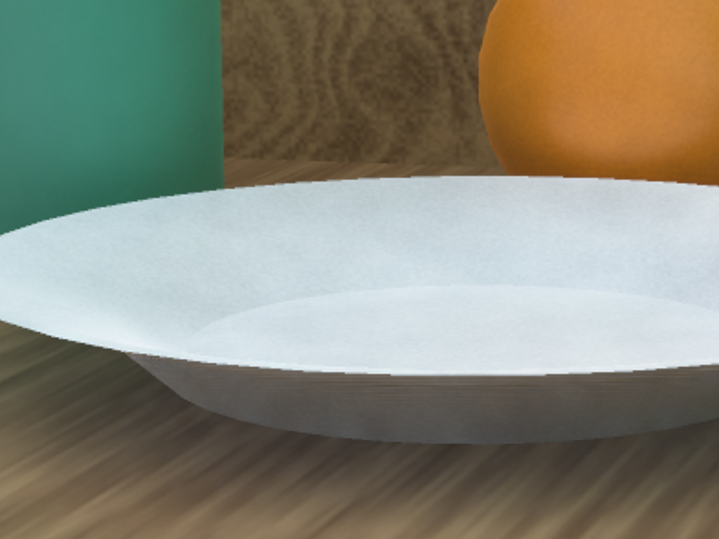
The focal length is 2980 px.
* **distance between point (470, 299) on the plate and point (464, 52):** 16 cm
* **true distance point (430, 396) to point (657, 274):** 10 cm
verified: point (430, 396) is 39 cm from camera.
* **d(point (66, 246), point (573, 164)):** 10 cm
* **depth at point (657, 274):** 48 cm
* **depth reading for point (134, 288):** 46 cm
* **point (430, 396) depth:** 39 cm
